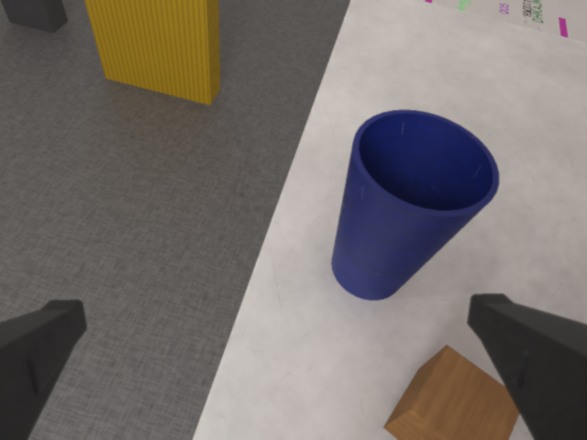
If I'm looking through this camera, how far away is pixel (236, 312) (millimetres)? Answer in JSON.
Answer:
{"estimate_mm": 1222}
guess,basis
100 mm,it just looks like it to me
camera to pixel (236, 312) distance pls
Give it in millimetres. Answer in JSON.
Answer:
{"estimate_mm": 1222}
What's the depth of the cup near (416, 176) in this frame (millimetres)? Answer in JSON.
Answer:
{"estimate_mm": 249}
